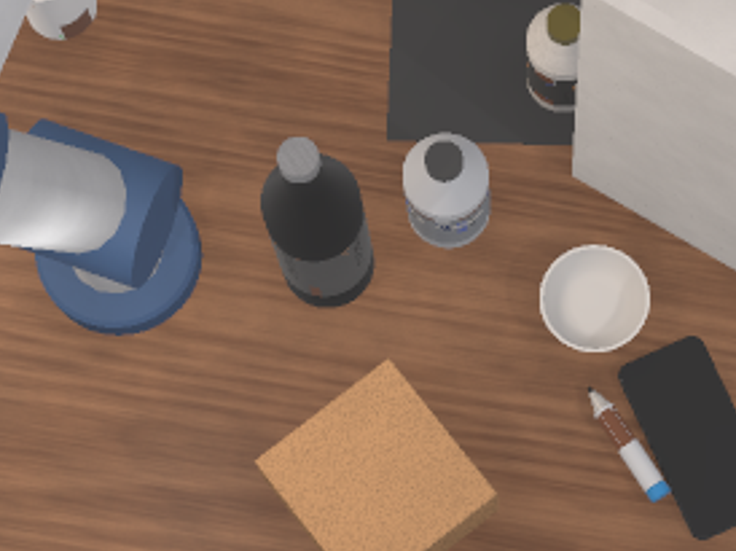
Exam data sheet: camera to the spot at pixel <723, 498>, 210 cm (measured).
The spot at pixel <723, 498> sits 210 cm from the camera.
